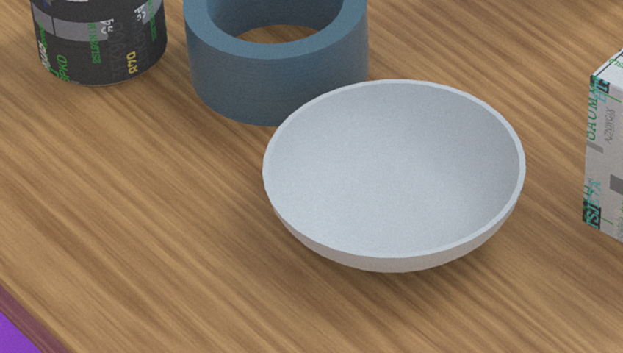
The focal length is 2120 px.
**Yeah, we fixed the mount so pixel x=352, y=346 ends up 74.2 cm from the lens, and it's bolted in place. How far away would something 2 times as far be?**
148.4 cm.

